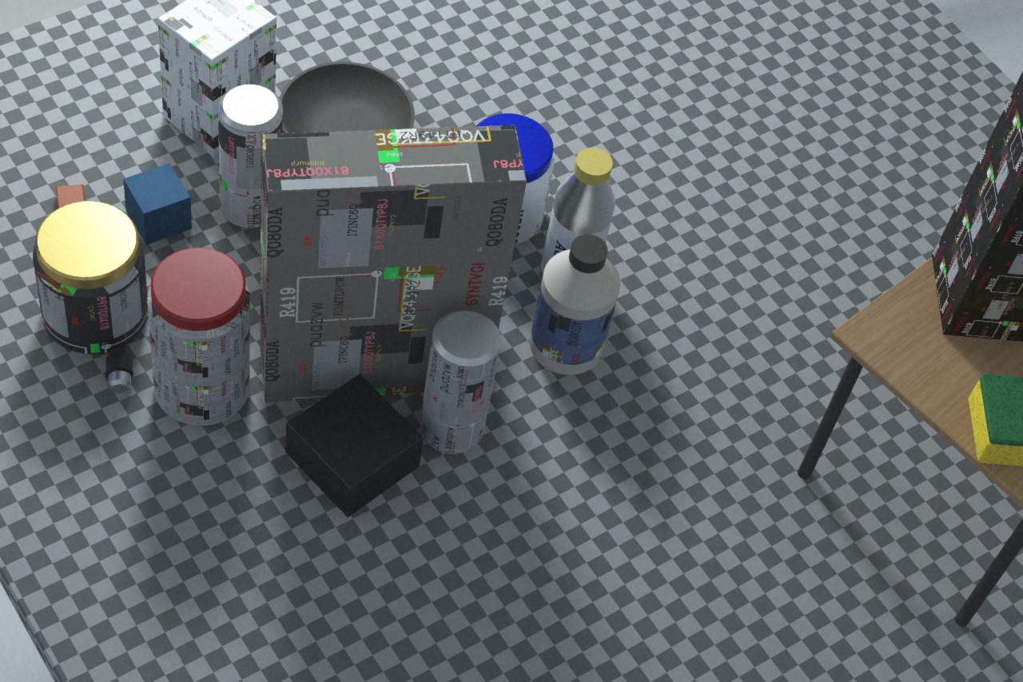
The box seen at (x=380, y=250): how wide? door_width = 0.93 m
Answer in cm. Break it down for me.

Depth ≈ 137.1 cm
Endpoints: (261, 268), (511, 259)
Size in the image = √((511 − 261)² + (268 − 259)²) = 250 px
Focal length ≈ 1820 px
Actual size = depth × size in the image / focal length = 137.1 × 250 / 1820 = 18.8 cm
